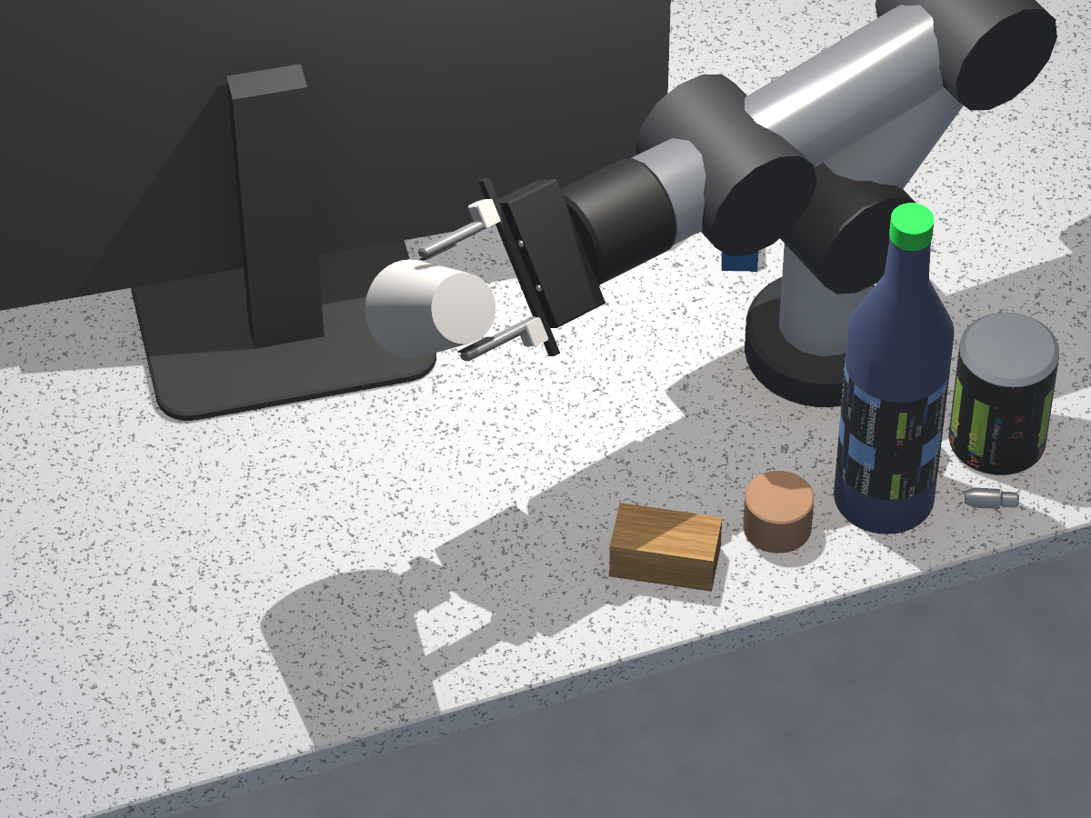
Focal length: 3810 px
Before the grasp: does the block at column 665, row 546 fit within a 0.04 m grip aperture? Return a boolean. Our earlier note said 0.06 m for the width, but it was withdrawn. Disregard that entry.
false

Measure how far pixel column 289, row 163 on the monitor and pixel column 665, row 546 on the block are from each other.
0.4 m

